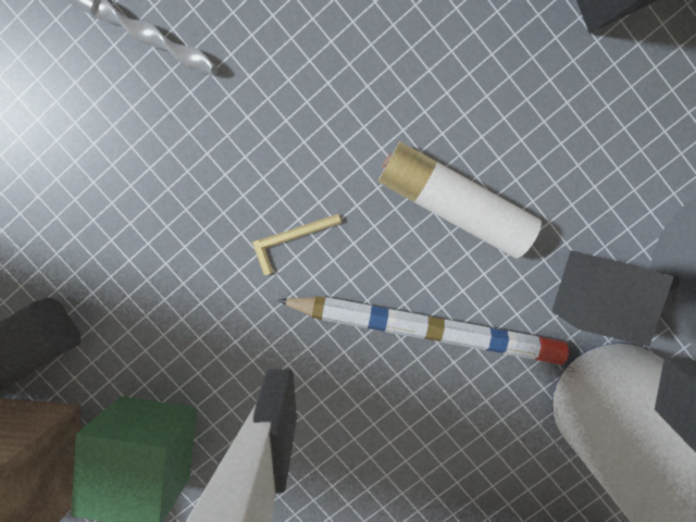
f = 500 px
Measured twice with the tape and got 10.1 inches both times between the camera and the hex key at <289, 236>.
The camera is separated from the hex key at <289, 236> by 10.1 inches.
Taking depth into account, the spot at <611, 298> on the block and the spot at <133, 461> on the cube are 9.3 inches apart.
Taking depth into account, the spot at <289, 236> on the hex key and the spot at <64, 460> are 6.7 inches apart.
